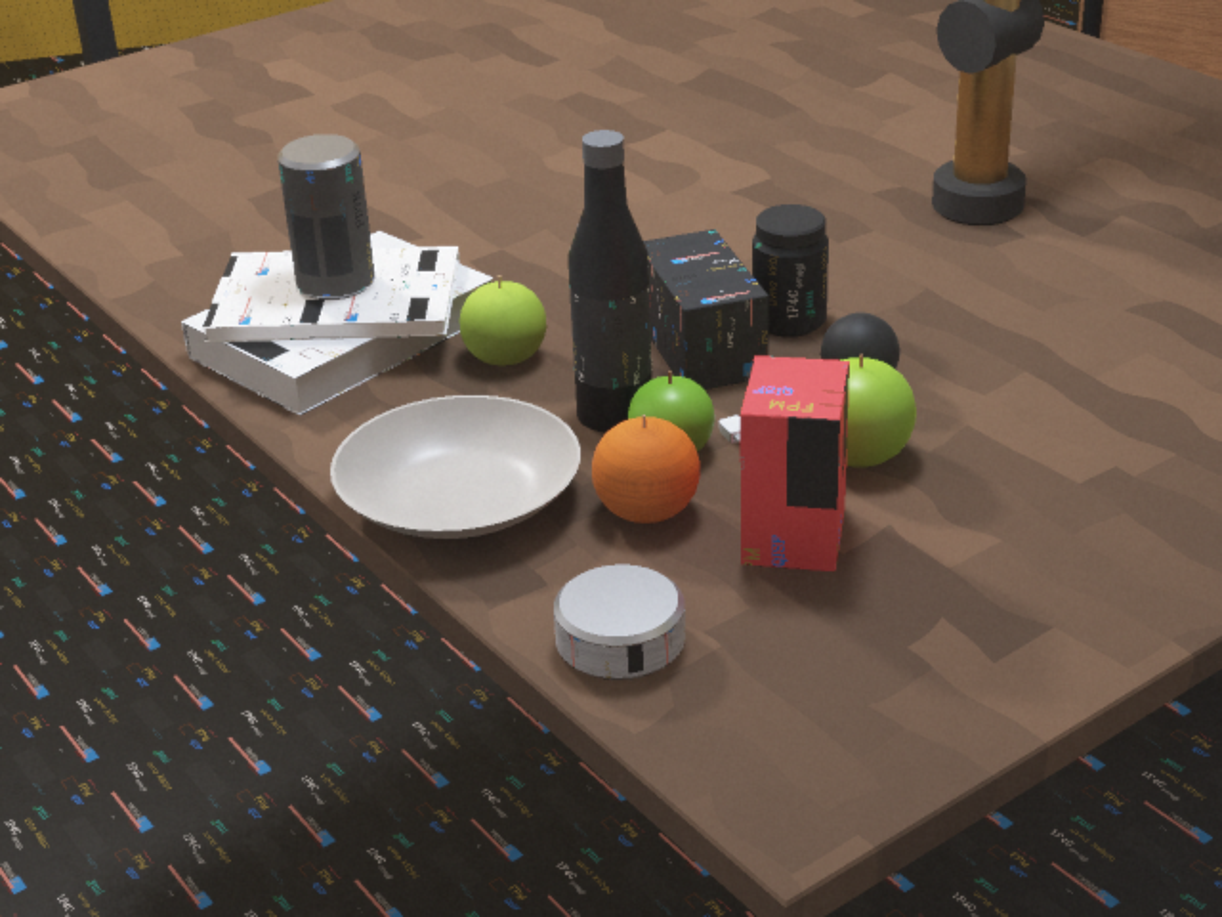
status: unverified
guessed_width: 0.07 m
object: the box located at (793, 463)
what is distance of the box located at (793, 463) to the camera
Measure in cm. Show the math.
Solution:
True size ≈ 6.8 cm
Endpoints: (742, 461), (845, 465)
Size in the image = √((845 − 742)² + (465 − 461)²) = 103 px
Focal length ≈ 1890 px
Depth = focal length × true size ÷ size in the image = 1890 × 6.8 ÷ 103 = 124.8 cm
